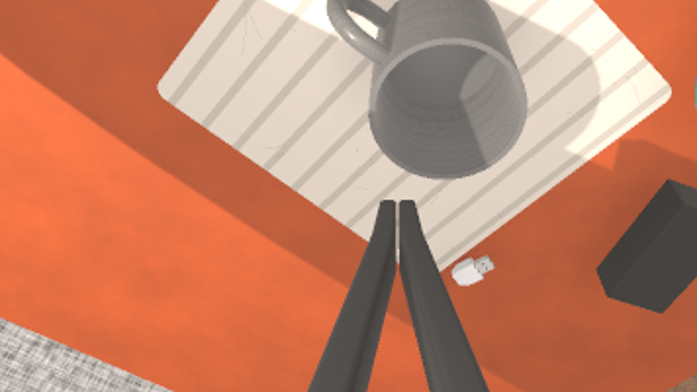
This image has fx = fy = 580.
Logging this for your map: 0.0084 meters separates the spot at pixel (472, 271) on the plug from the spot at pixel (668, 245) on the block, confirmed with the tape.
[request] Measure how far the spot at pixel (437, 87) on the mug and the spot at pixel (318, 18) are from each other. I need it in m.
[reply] 0.086 meters
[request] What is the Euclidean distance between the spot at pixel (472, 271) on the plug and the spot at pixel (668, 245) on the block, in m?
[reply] 0.0084 meters can't be right. It looks like about 0.14 meters.
